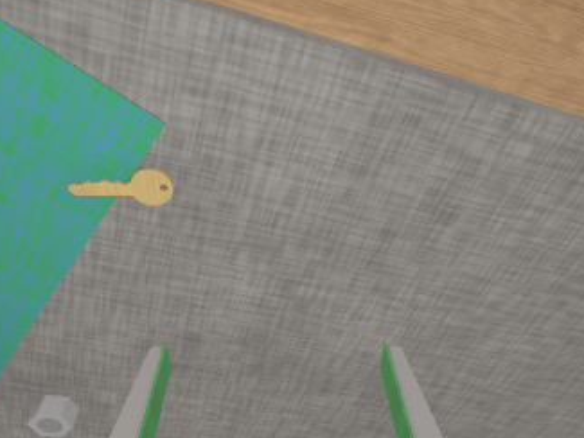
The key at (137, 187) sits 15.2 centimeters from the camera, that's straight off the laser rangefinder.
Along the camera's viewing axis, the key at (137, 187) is 15.2 centimeters out.
